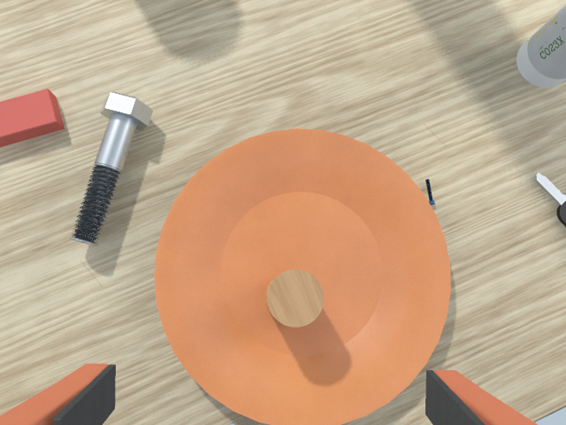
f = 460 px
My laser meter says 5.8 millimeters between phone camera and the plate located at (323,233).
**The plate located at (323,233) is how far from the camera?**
That 5.8 millimeters doesn't fit this picture. I'd estimate 335 millimeters.

